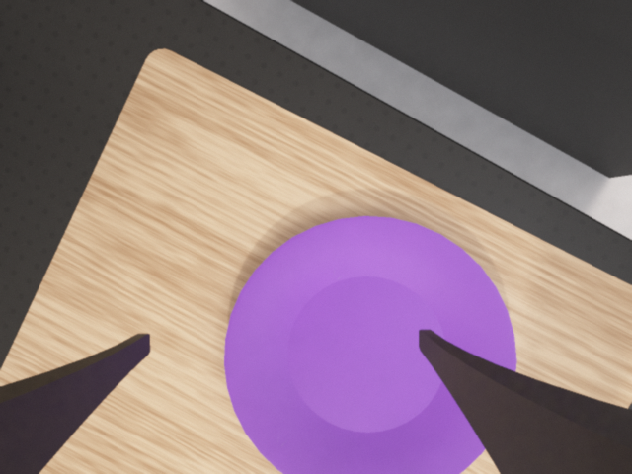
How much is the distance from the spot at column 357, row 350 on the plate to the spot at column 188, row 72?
244 mm.
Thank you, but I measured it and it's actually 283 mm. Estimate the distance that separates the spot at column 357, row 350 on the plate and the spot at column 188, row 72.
283 mm.
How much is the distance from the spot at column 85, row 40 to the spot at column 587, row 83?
917 mm.
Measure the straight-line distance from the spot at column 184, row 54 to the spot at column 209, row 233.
158 mm.
